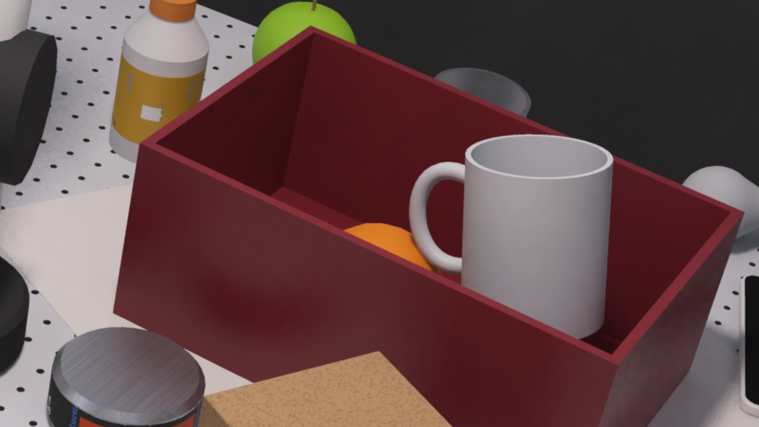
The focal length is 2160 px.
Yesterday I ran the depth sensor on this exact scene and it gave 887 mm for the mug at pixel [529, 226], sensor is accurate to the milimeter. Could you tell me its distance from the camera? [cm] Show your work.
Depth = 88.7 cm, as given
Answer: 88.7 cm
